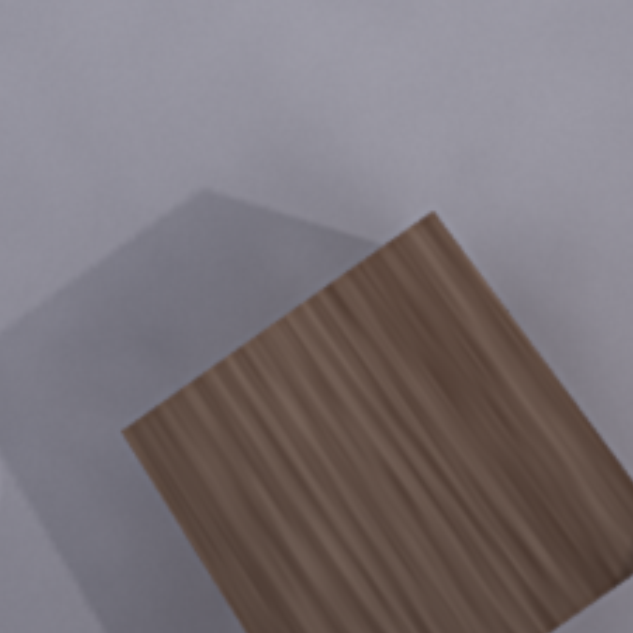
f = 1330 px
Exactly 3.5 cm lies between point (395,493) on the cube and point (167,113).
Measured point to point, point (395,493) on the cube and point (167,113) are 3.5 cm apart.
